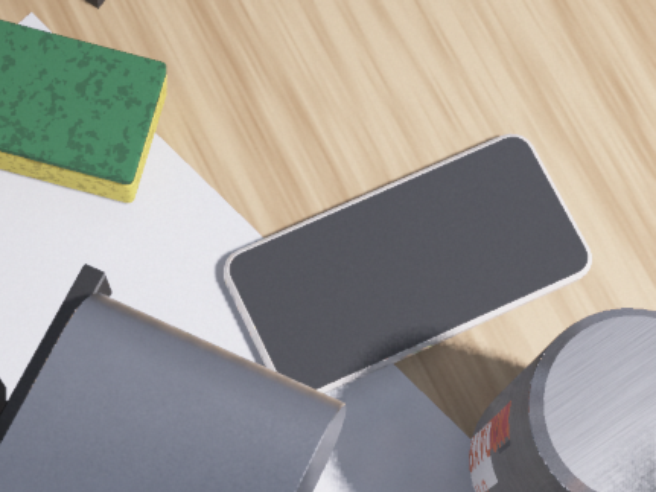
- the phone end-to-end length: 14.5 centimeters
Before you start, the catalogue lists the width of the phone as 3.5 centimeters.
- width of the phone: 3.5 centimeters
